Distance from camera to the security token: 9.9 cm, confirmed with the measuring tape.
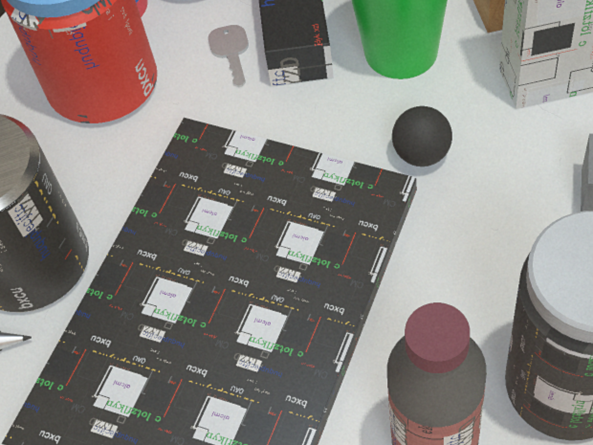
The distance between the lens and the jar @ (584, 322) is 47.1 cm.
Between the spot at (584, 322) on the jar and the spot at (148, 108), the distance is 37.9 cm.
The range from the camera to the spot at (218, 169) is 69 cm.
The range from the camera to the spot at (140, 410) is 60.5 cm.
